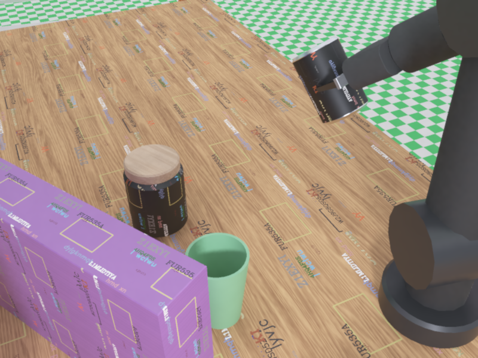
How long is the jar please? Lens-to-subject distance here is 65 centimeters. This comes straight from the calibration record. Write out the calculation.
Depth = 65.0 cm (as stated)
Endpoints: (148, 145), (164, 235)
Size in pixels = sqrt((164 - 148)**2 + (235 - 145)**2) = 91 px
Focal length ~ 510 px
Physical size = depth * size in pixels / focal length = 65.0 * 91 / 510 = 11.6 cm
